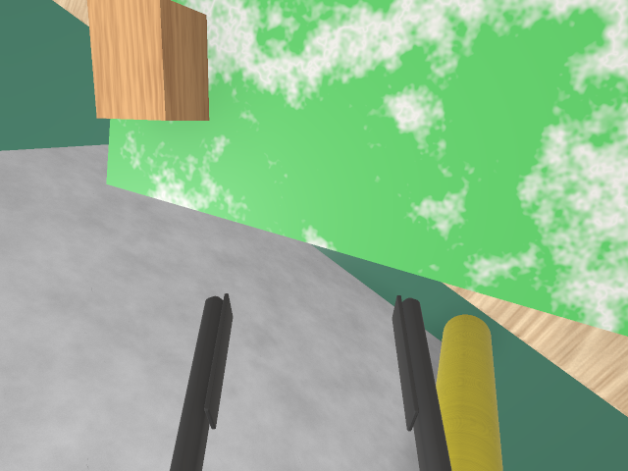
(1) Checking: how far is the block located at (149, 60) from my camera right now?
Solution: 201 millimetres
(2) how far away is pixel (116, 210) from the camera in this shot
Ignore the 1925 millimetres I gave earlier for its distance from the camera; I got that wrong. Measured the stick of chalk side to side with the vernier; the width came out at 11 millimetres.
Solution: 688 millimetres
